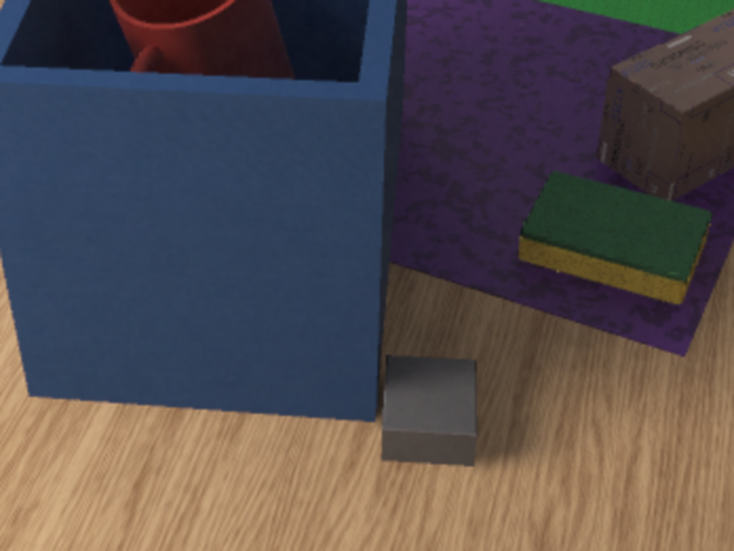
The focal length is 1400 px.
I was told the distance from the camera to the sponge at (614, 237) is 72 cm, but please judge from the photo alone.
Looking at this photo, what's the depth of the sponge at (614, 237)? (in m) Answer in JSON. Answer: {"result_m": 0.874}
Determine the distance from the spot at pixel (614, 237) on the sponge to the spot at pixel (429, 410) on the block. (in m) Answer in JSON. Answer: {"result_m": 0.188}
